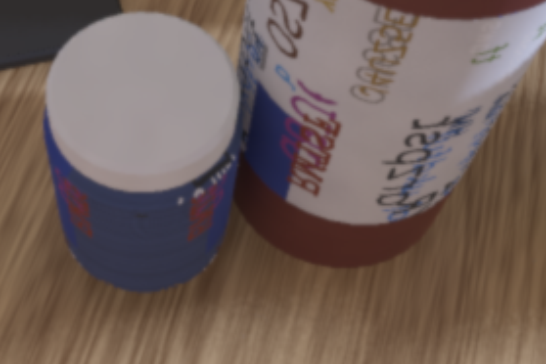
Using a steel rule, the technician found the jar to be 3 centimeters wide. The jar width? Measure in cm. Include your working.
Actual size = 3.0 cm (given)
So the width is 3.0 cm.
